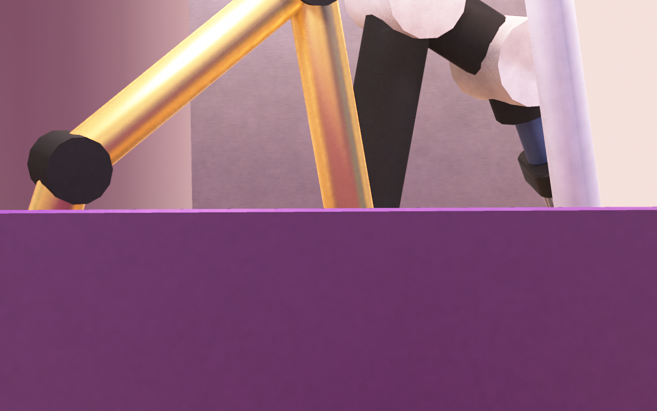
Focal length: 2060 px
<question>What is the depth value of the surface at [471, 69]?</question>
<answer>2.5 m</answer>
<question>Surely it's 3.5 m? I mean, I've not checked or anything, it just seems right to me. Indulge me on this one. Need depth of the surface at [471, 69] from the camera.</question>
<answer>2.5 m</answer>
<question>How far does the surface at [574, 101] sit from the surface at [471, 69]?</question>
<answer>0.2 m</answer>
